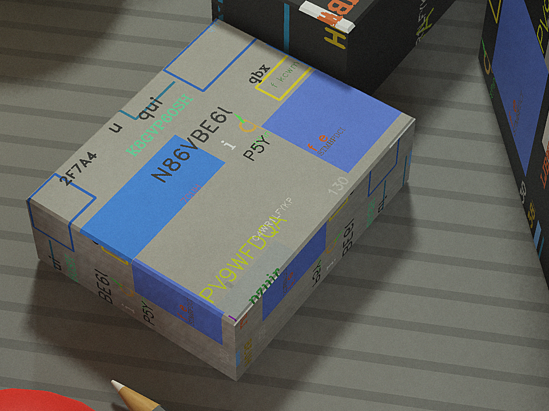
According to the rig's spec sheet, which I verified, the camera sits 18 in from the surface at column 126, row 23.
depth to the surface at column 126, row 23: 18 in
